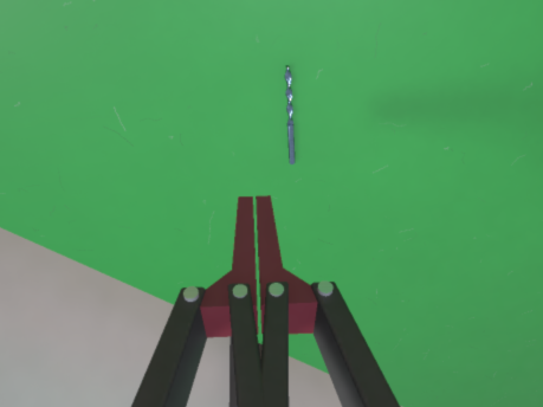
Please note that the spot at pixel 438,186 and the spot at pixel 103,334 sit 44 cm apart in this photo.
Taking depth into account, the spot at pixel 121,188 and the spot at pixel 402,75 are 22.6 cm apart.
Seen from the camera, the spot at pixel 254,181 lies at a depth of 31.5 cm.
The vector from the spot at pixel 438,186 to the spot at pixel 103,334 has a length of 44 cm.
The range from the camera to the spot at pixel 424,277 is 42.3 cm.
